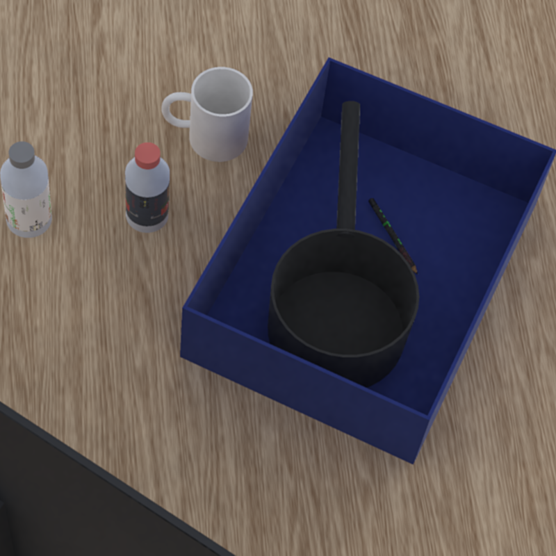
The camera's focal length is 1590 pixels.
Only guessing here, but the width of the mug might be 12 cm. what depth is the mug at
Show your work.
Physical span ~ 10.3 cm
Edge pixels: (189, 138), (249, 83)
Span in the image = sqrt((249 - 189)**2 + (138 - 83)**2) = 81 px
Distance from the camera = focal length * physical span / span in the image = 1590 * 10.3 / 81 = 202.2 cm
